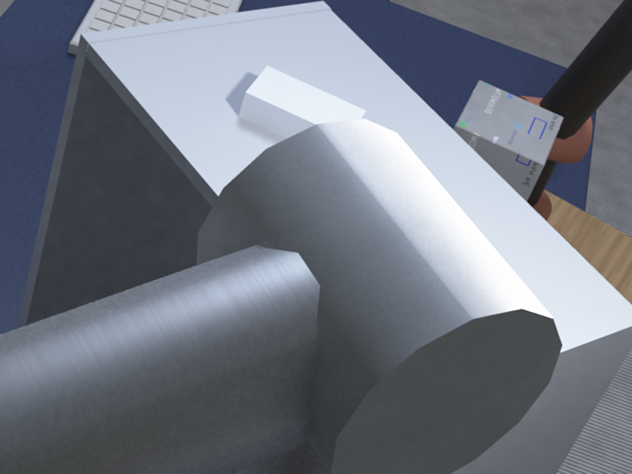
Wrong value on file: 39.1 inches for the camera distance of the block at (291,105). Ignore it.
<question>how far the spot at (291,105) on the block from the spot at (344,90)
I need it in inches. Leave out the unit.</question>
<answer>2.8</answer>
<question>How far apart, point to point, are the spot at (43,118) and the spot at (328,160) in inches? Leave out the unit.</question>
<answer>35.2</answer>
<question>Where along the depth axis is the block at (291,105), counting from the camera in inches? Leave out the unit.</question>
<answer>33</answer>
